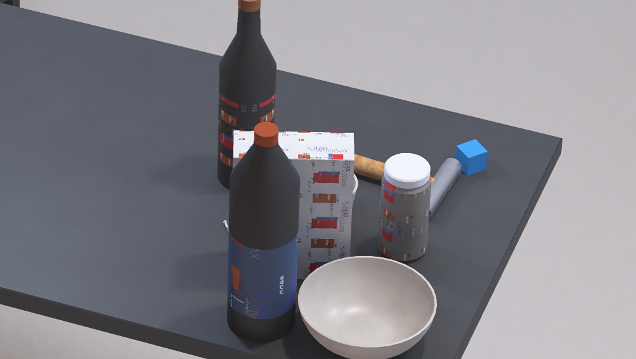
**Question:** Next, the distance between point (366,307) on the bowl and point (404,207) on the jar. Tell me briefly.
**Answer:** Straight line: 0.14 meters.

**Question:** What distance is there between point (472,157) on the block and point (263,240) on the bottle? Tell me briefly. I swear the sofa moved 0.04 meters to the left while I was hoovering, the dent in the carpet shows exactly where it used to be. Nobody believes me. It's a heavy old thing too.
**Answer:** roughly 0.47 meters

